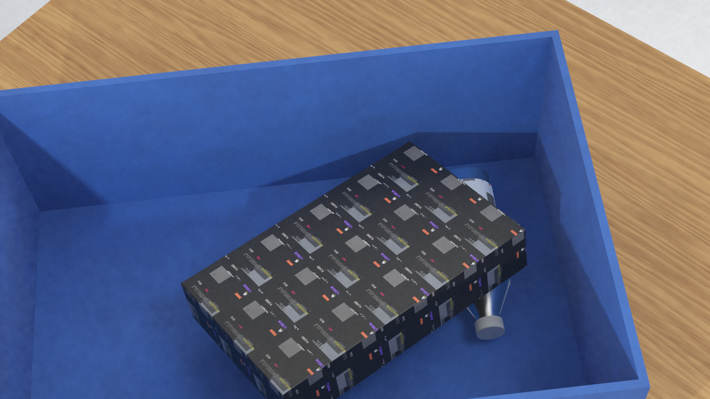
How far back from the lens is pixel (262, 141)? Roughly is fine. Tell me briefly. Measured from the camera, pixel (262, 141) is 131 centimeters away.
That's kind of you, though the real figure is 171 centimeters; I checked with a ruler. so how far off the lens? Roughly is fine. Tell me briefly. The z-distance from the camera to pixel (262, 141) is 171 centimeters.
